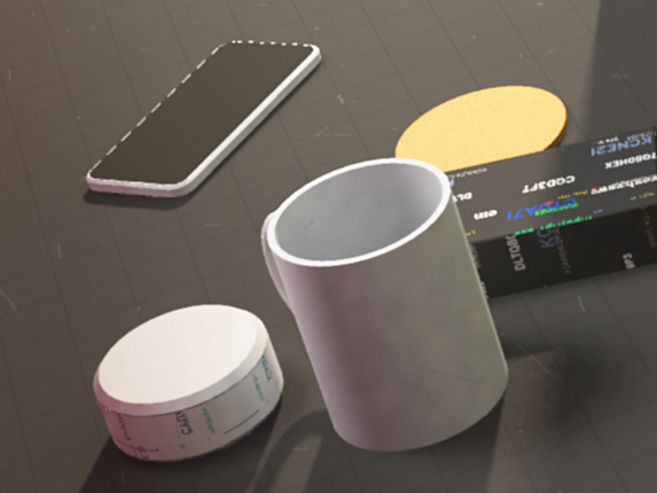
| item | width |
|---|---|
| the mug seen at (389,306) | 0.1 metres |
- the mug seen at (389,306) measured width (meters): 0.1
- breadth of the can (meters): 0.1
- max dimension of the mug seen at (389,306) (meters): 0.16
